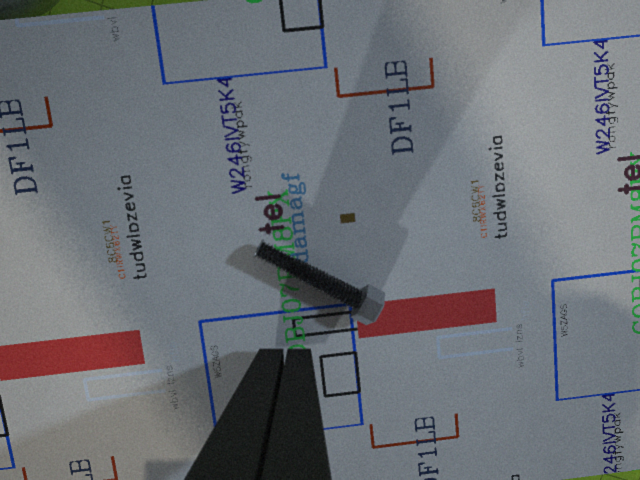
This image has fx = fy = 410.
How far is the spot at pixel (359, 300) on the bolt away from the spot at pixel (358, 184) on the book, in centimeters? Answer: 3.3
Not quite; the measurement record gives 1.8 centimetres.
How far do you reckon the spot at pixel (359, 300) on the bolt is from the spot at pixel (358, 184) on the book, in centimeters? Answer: 1.8
